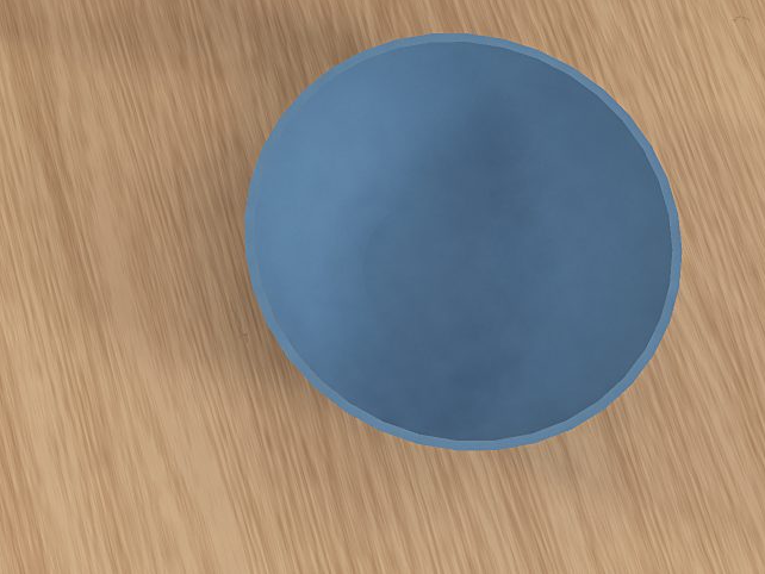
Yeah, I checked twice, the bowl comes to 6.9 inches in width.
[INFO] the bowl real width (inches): 6.9
